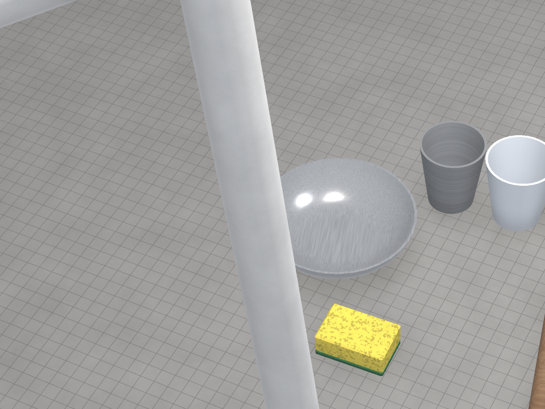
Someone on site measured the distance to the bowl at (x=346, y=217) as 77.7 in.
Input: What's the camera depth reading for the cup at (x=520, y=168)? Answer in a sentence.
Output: The camera is 77.1 in from the cup at (x=520, y=168).
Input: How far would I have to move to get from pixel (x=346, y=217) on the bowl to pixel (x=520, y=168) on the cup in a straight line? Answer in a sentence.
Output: It comes to 8.9 in.
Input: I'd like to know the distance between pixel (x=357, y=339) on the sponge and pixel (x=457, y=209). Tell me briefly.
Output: Straight line: 10.2 in.
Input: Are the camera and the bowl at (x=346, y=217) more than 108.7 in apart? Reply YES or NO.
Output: NO
